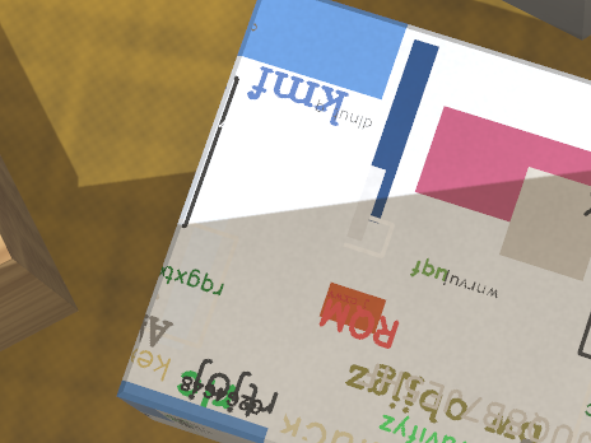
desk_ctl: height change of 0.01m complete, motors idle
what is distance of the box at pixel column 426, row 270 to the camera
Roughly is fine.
0.29m

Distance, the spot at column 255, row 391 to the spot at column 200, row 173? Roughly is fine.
0.03m

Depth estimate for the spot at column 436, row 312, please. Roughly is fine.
0.29m

